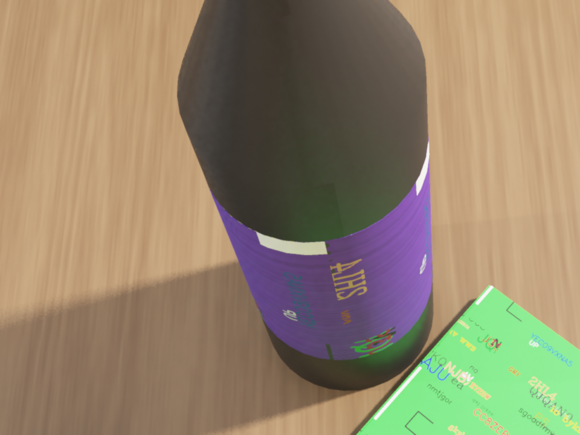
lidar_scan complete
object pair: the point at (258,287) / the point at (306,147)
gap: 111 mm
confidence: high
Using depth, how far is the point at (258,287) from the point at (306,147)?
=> 111 mm
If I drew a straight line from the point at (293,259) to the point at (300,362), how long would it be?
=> ~112 mm
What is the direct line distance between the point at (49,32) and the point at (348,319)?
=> ~276 mm
